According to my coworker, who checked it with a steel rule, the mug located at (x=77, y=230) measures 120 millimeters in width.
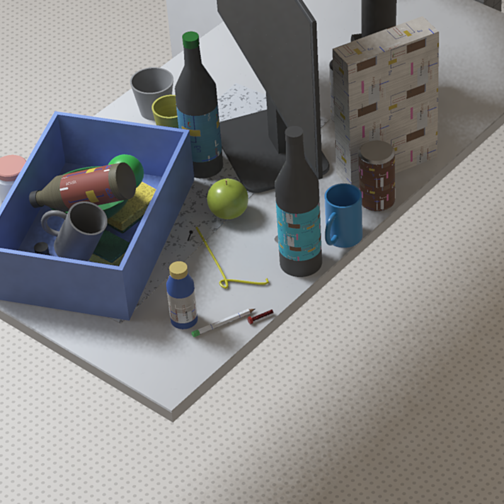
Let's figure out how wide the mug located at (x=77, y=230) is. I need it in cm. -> 12 cm
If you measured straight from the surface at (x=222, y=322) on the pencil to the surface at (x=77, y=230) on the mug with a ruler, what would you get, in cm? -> 38 cm
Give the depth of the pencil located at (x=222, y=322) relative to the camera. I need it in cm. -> 405 cm
